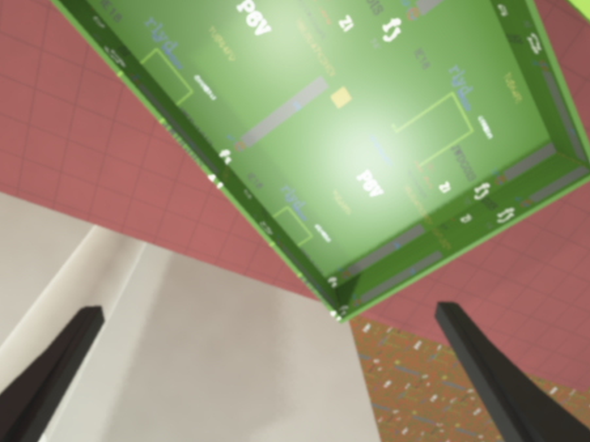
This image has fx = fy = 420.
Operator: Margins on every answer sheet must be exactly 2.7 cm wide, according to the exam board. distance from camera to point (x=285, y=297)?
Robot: 96.5 cm from the camera.
